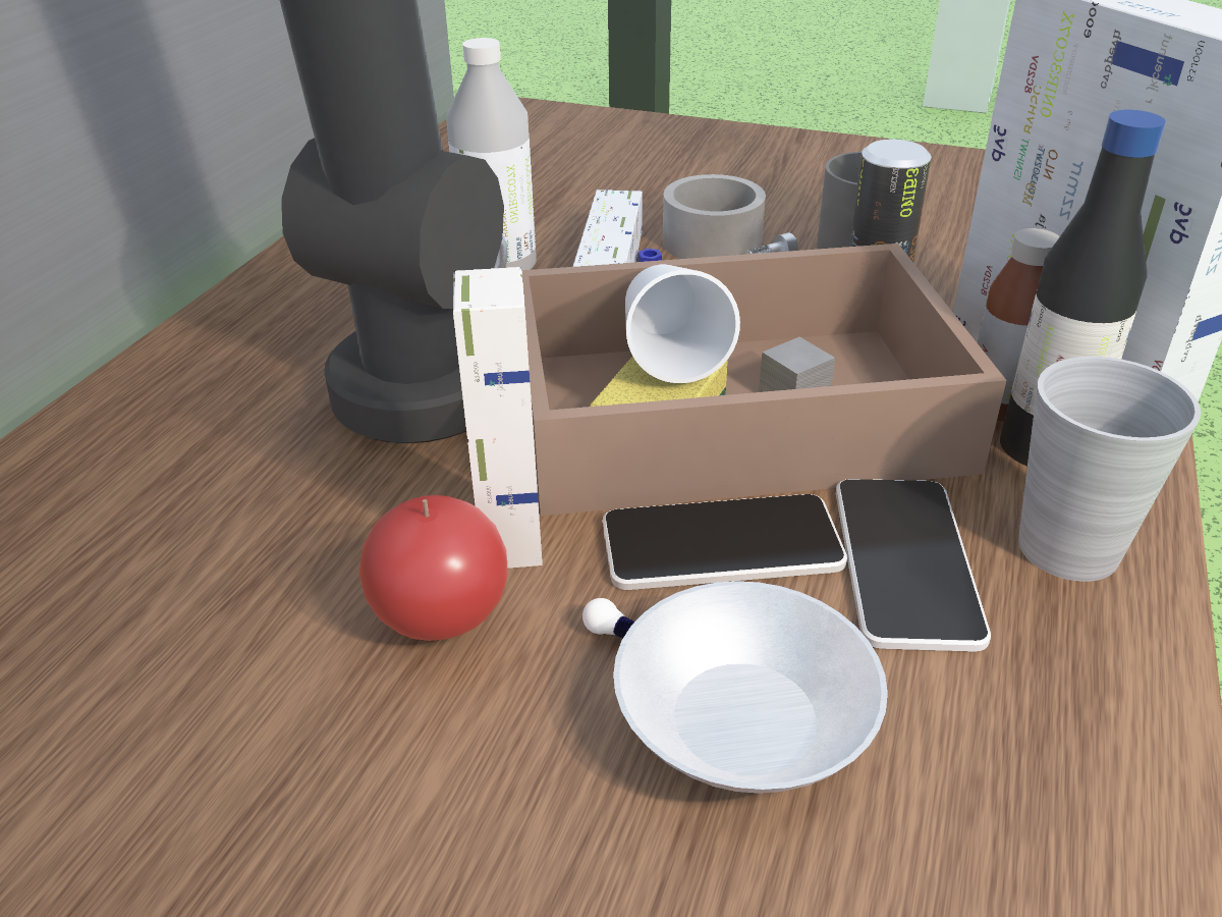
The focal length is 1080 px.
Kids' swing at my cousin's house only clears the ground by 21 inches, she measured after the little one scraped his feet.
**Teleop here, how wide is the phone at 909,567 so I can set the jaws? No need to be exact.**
About 3 inches.

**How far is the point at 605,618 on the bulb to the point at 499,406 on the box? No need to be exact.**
About 5 inches.

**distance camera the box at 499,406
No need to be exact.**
About 23 inches.

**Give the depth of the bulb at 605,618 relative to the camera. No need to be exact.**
About 24 inches.

